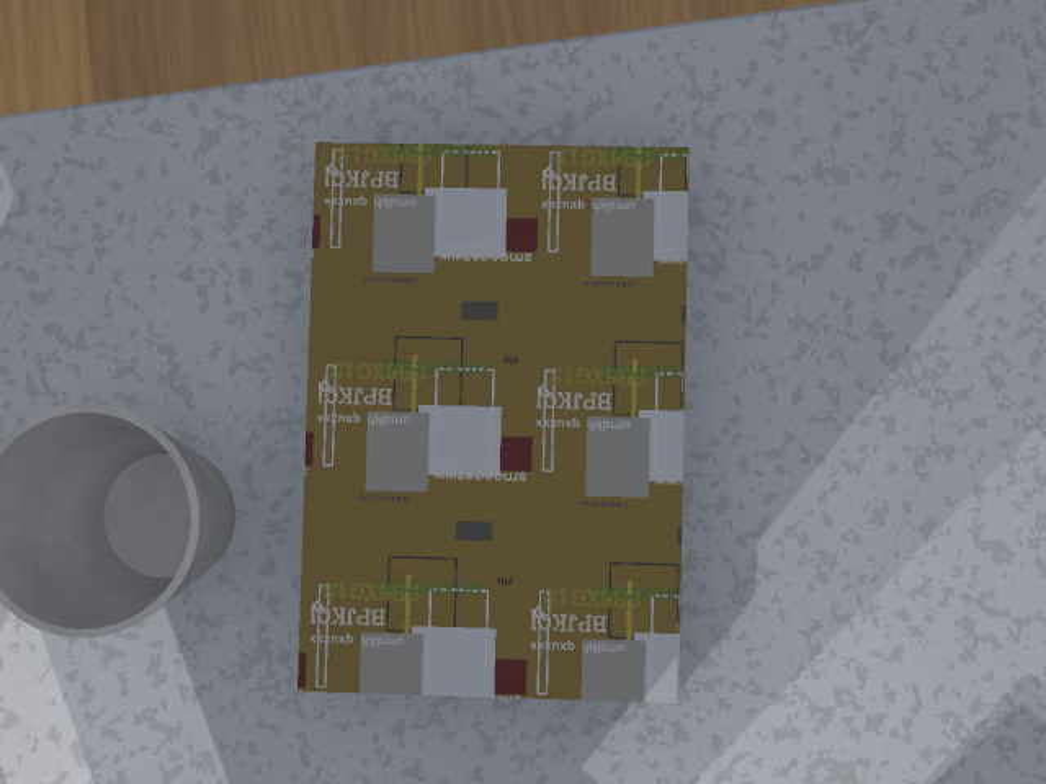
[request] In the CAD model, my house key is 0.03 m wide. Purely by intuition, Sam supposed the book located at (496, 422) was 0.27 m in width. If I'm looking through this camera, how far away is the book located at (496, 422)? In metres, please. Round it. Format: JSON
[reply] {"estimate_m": 0.63}
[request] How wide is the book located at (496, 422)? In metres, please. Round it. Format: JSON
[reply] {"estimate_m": 0.15}
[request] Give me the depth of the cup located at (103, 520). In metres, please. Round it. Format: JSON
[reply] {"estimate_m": 0.66}
